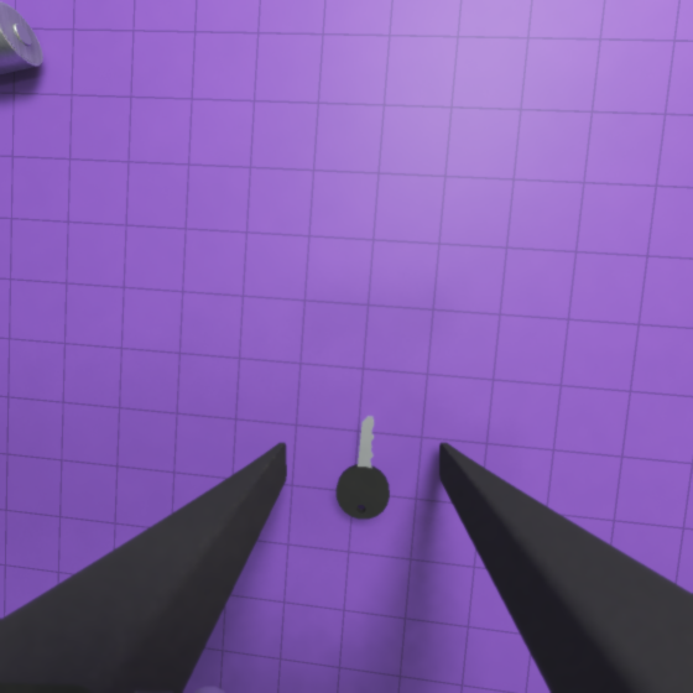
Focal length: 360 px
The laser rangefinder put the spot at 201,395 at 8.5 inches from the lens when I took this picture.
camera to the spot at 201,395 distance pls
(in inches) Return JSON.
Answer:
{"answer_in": 8.5}
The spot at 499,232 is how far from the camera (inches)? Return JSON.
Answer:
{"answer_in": 7.8}
